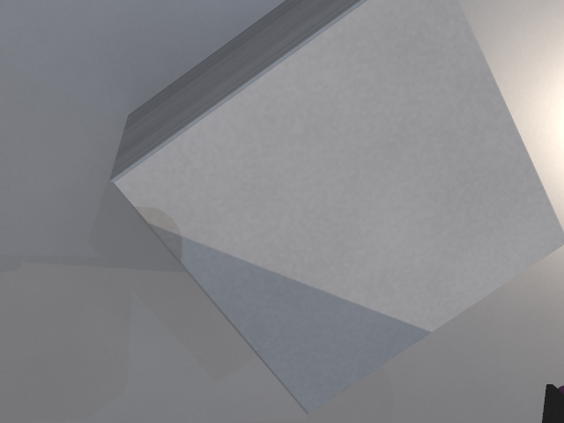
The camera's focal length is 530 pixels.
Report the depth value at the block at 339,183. The block at 339,183 has a depth from the camera of 75 mm.
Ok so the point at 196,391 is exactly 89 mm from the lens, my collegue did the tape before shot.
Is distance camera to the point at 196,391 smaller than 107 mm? yes
